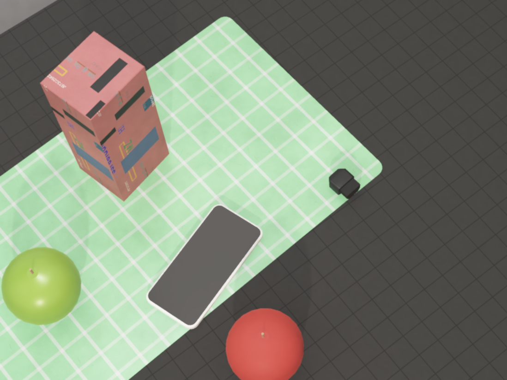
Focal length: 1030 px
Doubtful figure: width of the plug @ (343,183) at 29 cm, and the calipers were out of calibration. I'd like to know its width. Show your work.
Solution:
Distance ≈ 118.4 cm
Edges: (333, 173), (354, 194)
Apparent size = √((354 - 333)² + (194 - 173)²) = 30 px
True size = distance × apparent size / focal length = 118.4 × 30 / 1030 = 3.4 cm
